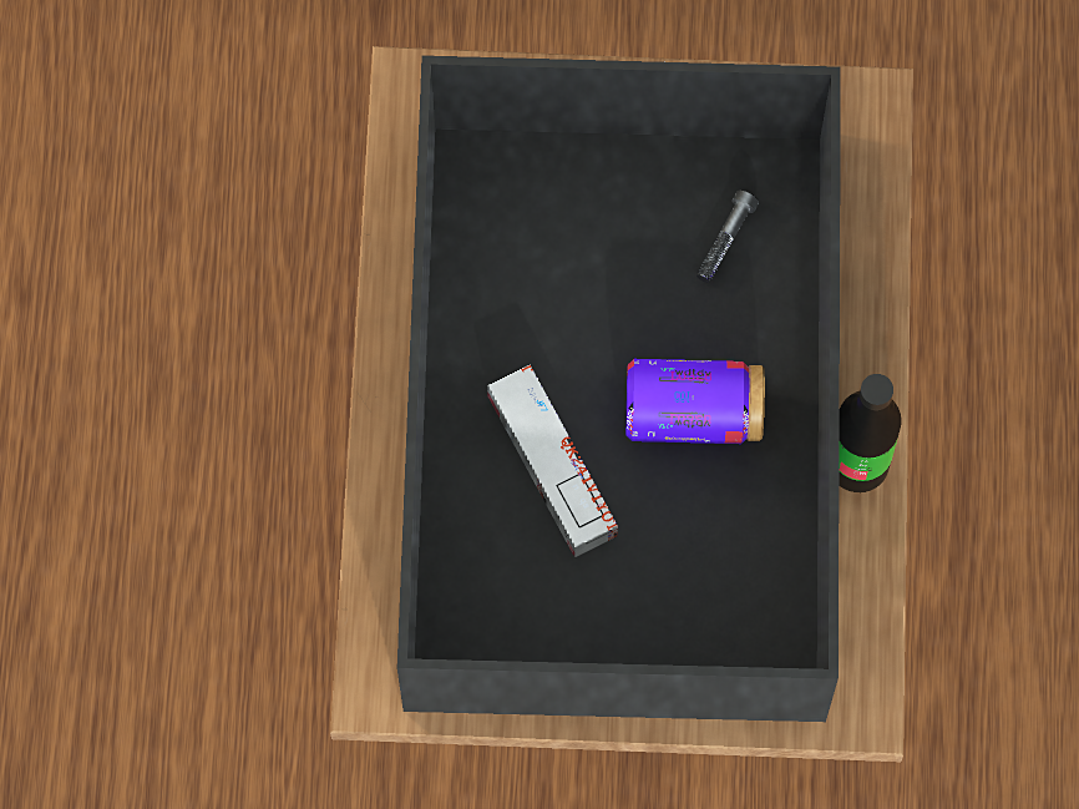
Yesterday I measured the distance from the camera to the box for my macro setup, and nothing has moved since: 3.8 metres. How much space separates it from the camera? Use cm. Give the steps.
Depth ≈ 380.0 cm (from the question)
Answer: 380.0 cm
